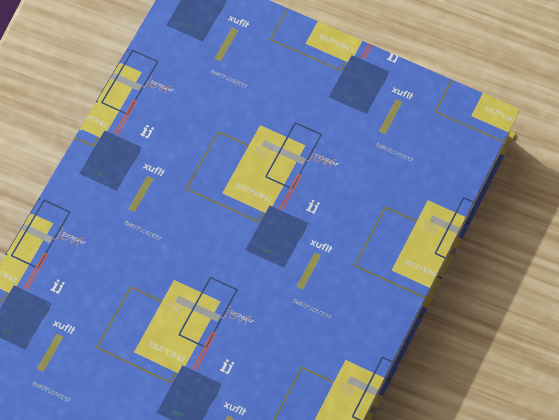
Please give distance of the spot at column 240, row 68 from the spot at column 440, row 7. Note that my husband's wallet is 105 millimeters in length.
78 millimeters

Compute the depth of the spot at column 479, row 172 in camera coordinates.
694 millimeters

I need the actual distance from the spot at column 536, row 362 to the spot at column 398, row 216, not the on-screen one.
64 millimeters

